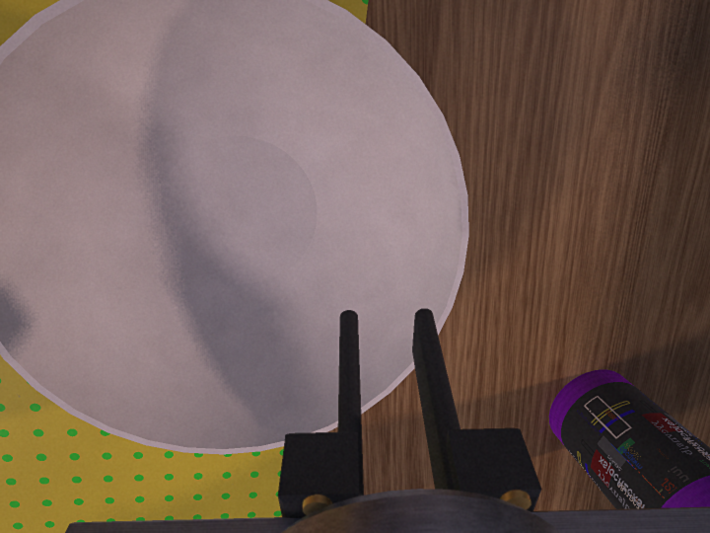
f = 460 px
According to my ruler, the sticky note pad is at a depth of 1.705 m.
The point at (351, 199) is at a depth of 0.24 m.
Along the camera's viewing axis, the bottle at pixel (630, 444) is 0.269 m out.
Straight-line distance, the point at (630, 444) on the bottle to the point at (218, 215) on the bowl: 0.266 m.
